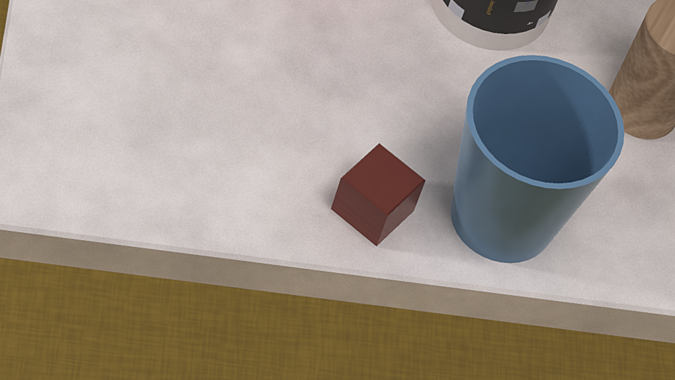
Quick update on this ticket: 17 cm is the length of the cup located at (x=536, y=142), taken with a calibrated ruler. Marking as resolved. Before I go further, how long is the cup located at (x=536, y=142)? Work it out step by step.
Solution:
Real span ≈ 17.0 cm (given)
There's nothing to calculate: the length is 17.0 cm.
